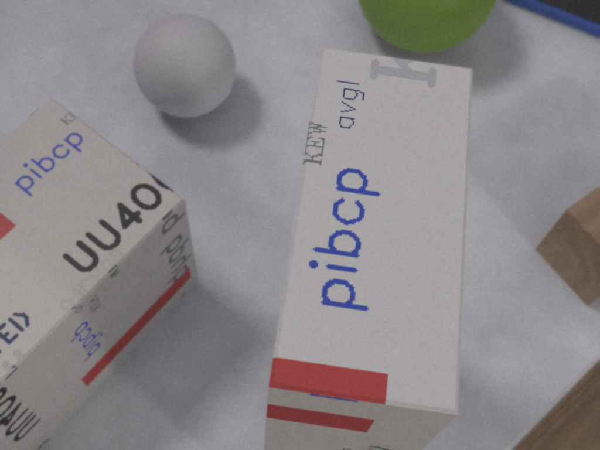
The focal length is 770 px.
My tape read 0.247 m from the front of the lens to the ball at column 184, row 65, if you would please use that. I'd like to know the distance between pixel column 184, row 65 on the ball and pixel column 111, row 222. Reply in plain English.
Between pixel column 184, row 65 on the ball and pixel column 111, row 222, the distance is 0.074 m.
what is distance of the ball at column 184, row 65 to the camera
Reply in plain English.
The depth of the ball at column 184, row 65 is 0.247 m.
